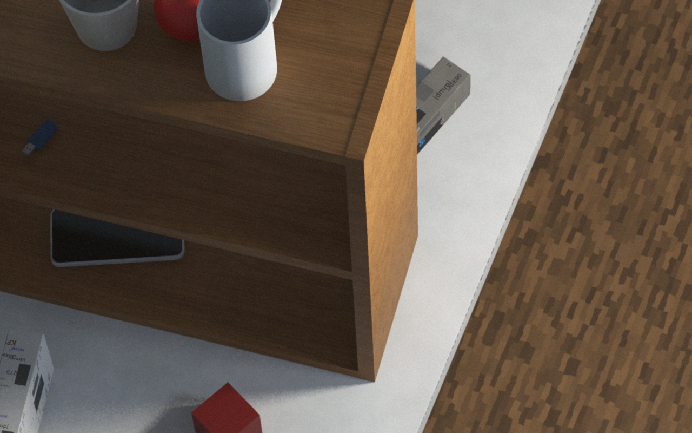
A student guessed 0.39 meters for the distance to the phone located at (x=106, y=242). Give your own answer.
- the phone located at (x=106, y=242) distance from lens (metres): 3.06
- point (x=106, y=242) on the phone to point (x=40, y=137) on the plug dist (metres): 0.24
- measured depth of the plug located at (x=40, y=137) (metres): 2.84
